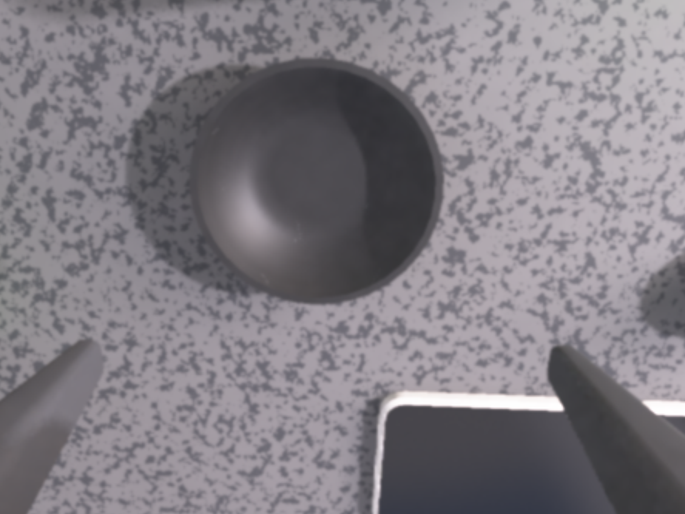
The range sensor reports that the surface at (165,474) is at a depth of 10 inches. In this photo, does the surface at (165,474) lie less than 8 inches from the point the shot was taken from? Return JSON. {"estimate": false}
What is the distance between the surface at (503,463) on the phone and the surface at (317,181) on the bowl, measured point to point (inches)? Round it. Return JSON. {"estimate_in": 5}
